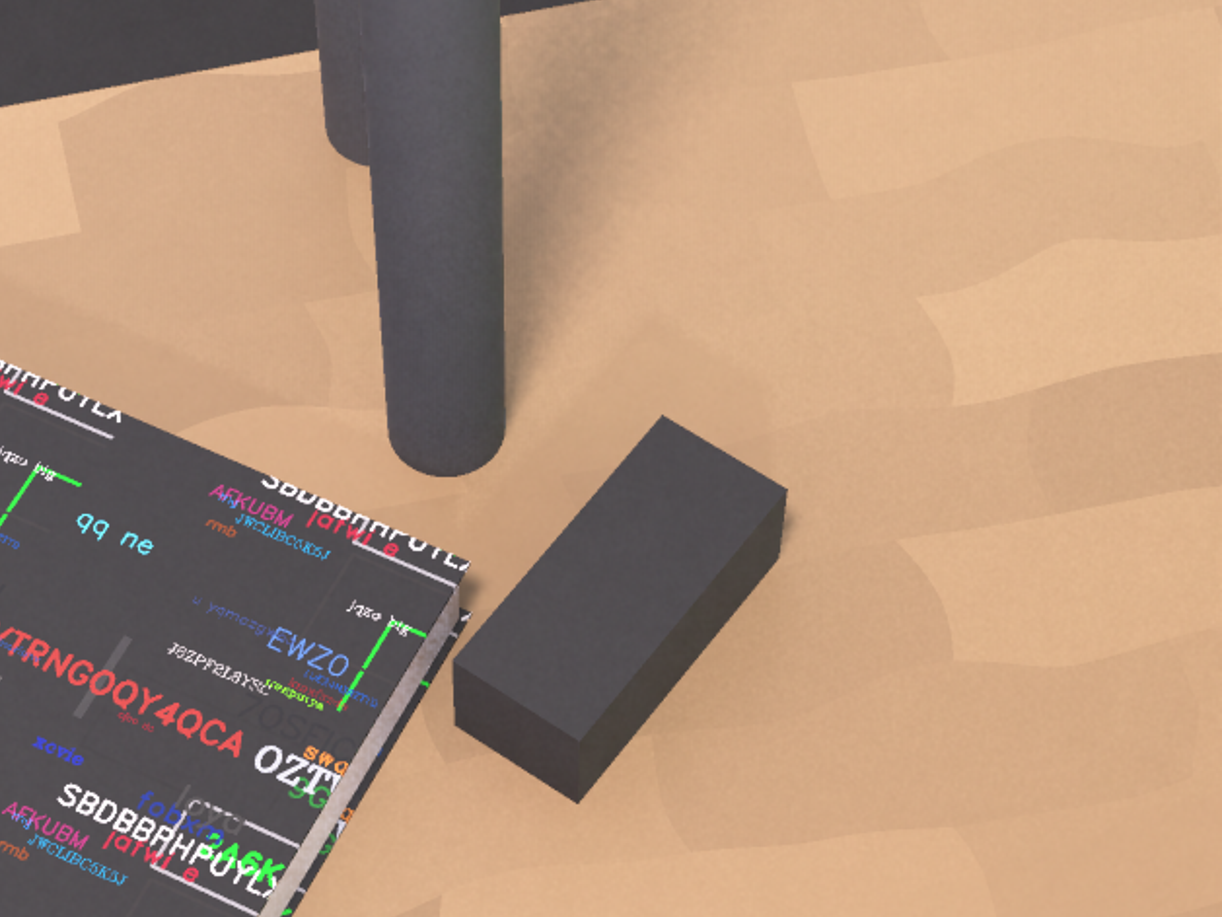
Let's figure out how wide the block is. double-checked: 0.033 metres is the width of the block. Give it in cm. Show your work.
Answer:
Physical size ~ 3.3 cm, as given
There's nothing to calculate: the width is 3.3 cm.
